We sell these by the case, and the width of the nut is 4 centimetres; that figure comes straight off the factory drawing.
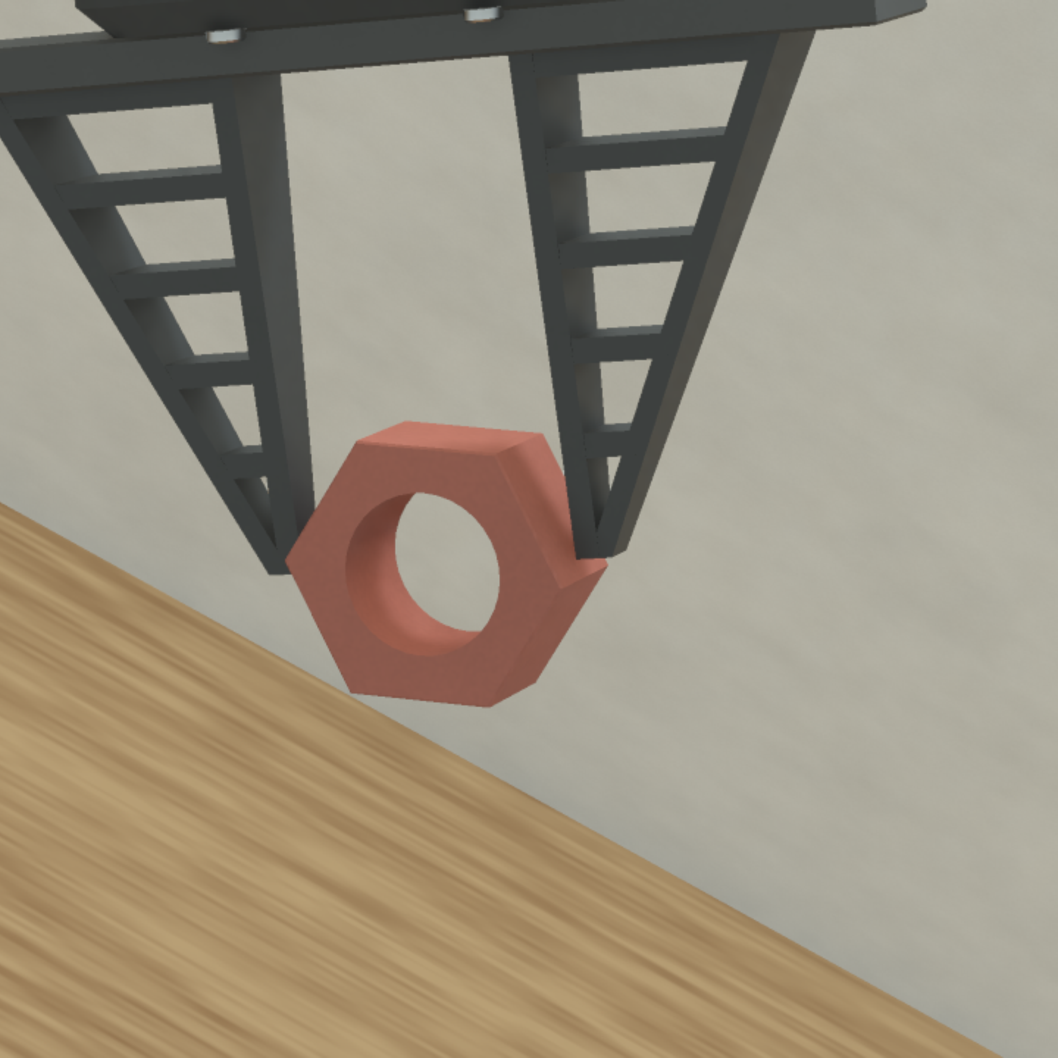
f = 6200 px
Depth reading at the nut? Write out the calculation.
True span ≈ 4.0 cm (your figure)
Edges: (317, 627), (568, 501)
Span in the image = √((568 - 317)² + (627 - 501)²) = 281 px
Distance from the camera = focal length · true span / span in the image = 6200 · 4.0 / 281 = 88.3 cm
